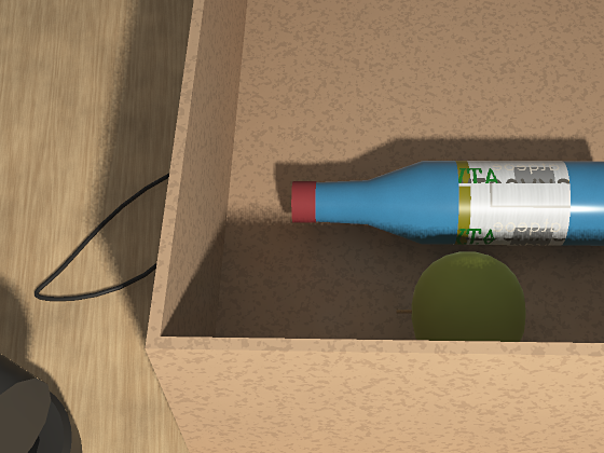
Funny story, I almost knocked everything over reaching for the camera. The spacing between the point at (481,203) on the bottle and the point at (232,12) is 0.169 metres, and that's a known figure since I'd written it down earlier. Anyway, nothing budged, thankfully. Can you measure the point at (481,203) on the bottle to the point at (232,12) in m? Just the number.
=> 0.169
